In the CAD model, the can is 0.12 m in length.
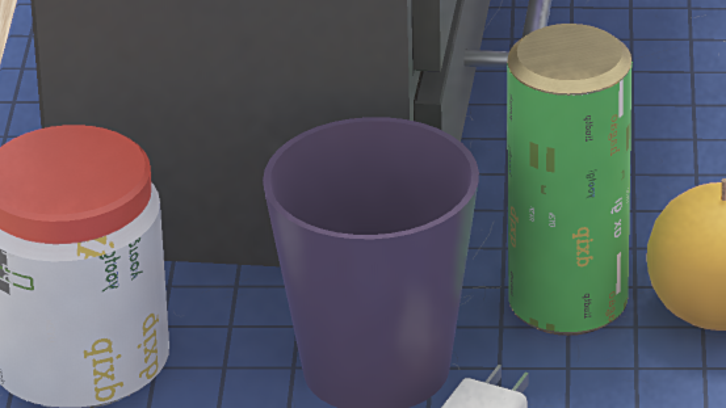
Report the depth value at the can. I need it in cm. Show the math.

Real size ≈ 12.0 cm (given)
Opposite edges: (569, 24), (569, 335)
Apparent size = 335 - 24 = 311 px
Focal length ≈ 3620 px
Depth = focal length · real size / apparent size = 3620 · 12.0 / 311 = 139.7 cm
